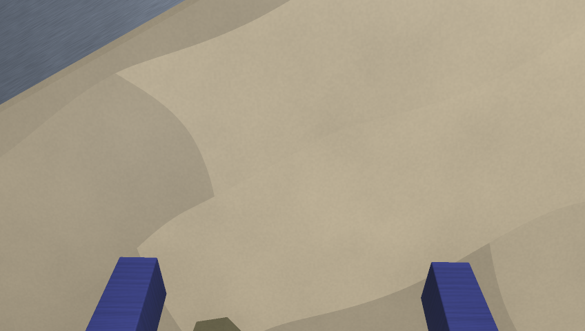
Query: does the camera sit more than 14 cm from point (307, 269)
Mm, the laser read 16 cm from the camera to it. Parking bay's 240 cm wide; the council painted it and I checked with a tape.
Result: Yes.
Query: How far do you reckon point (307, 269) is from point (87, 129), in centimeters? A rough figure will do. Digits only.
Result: 8
